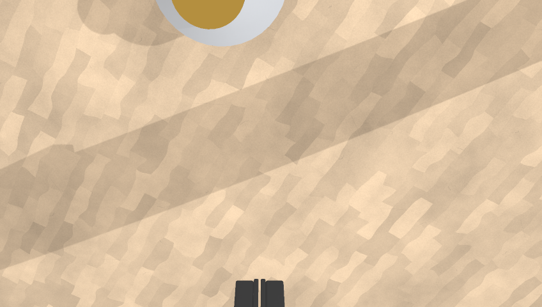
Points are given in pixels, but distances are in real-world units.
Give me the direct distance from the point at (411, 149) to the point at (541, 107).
~97 mm.
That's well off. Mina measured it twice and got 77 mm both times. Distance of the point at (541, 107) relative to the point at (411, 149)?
77 mm.
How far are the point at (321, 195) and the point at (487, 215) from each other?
~111 mm.
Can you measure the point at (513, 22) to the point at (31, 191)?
~305 mm.
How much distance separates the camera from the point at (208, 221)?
~322 mm.
